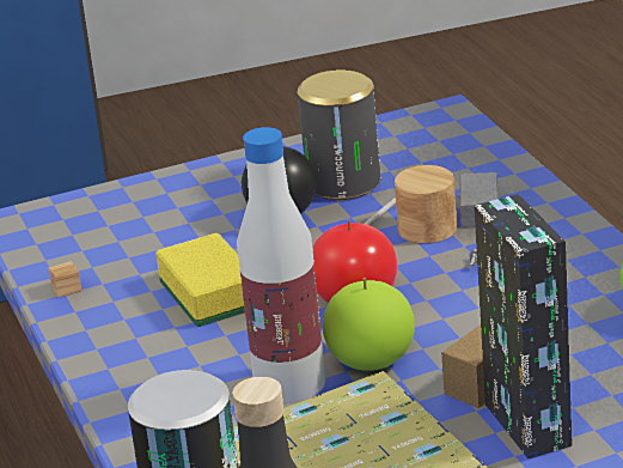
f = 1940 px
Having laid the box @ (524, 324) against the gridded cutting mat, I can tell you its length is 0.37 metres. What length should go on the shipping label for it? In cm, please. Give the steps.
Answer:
Actual size = 37.0 cm (from the question)
No estimate is needed, so the answer is 37.0 cm.
